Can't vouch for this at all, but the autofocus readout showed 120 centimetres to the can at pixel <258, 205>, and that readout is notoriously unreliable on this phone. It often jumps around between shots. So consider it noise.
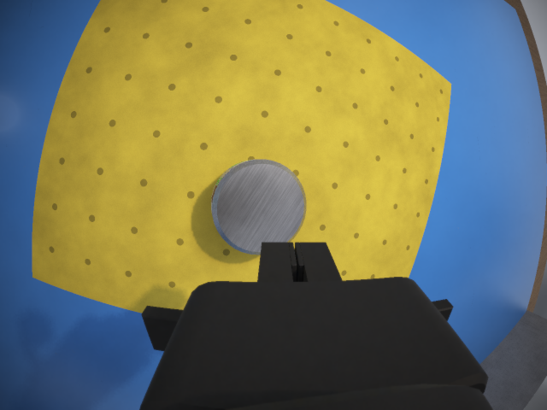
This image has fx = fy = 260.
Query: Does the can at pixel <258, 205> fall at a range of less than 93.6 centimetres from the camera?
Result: yes
